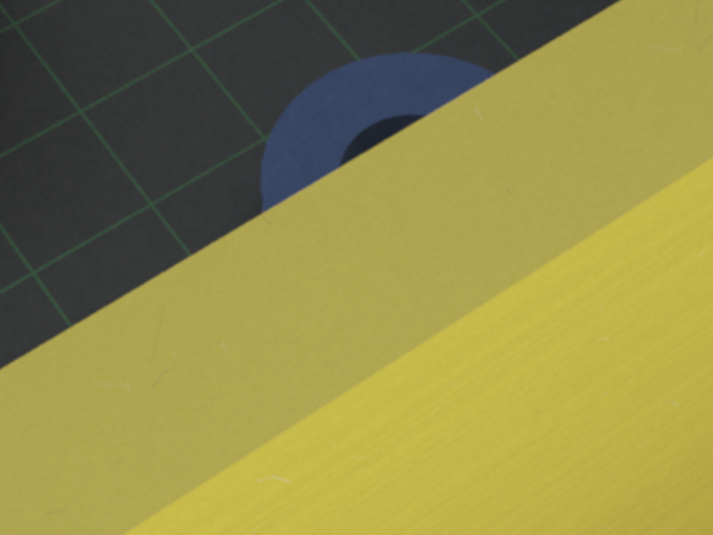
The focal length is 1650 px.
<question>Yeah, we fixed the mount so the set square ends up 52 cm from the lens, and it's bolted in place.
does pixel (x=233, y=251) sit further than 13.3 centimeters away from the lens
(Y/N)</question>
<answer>Y</answer>
